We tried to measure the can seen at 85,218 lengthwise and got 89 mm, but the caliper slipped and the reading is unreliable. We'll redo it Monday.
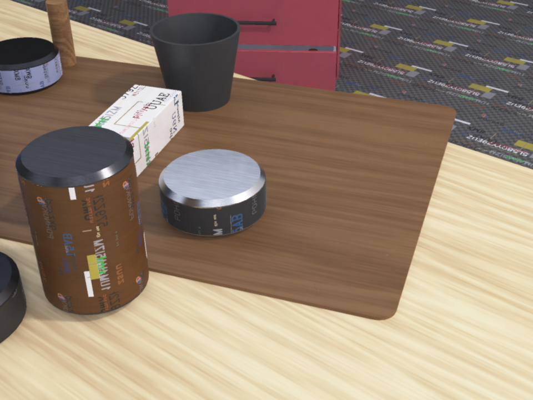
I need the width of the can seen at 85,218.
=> approx. 72 mm
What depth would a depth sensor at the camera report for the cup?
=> approx. 729 mm
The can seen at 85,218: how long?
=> approx. 126 mm
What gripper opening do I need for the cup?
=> approx. 75 mm
